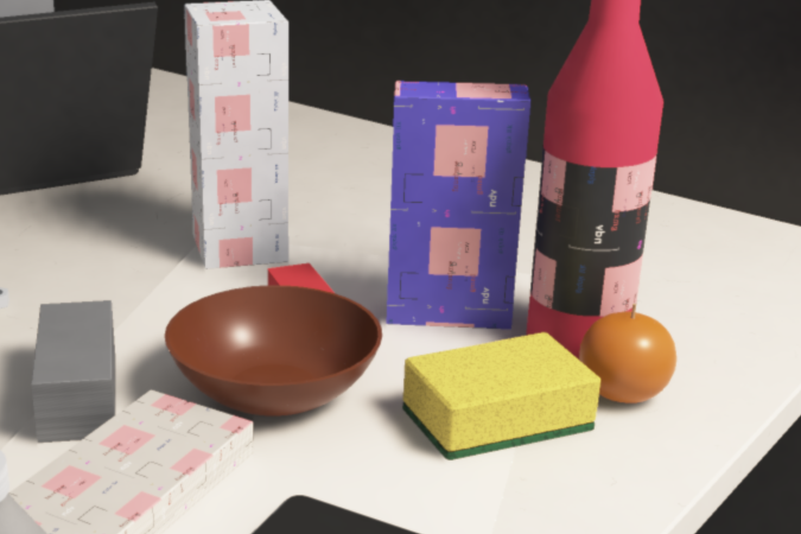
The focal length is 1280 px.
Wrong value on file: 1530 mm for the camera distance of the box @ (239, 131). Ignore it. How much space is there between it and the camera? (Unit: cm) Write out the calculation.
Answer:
True size ≈ 7.9 cm
Endpoints: (190, 136), (287, 132)
Apparent size = √((287 - 190)² + (136 - 132)²) = 97 px
Depth = focal length · true size / apparent size = 1280 · 7.9 / 97 = 104.2 cm
